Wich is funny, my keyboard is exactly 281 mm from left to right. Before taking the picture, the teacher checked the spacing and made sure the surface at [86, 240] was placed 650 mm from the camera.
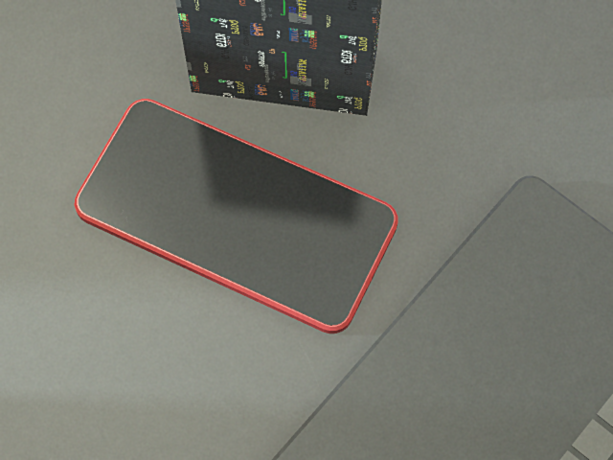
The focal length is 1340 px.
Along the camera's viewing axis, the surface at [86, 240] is 650 mm out.
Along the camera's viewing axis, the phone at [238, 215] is 646 mm out.
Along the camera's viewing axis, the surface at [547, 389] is 610 mm out.
